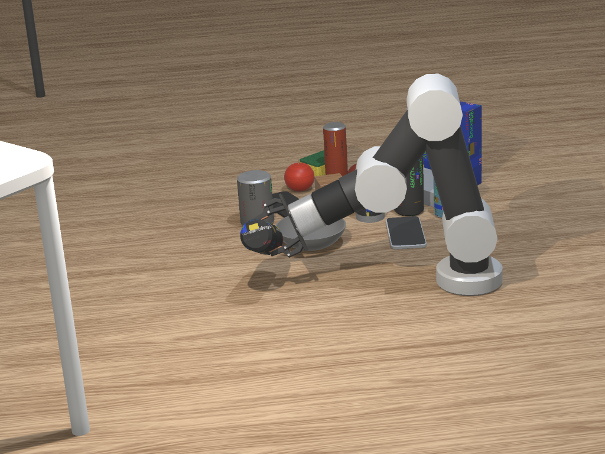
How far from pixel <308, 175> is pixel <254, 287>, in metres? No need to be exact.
approx. 0.5 m

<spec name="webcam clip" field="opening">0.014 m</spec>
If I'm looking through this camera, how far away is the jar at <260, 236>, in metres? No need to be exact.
approx. 2.2 m

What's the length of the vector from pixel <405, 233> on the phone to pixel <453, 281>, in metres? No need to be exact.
approx. 0.3 m

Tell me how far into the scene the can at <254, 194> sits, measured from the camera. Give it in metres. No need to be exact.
approx. 2.6 m

